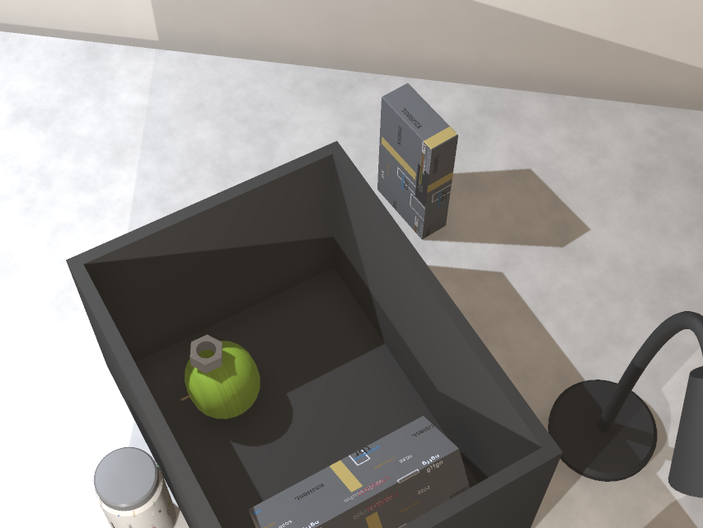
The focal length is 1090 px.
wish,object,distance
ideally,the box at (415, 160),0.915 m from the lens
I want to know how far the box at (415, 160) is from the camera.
I'd say 1.236 m.
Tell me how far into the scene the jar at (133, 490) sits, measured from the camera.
It's about 1.029 m away.
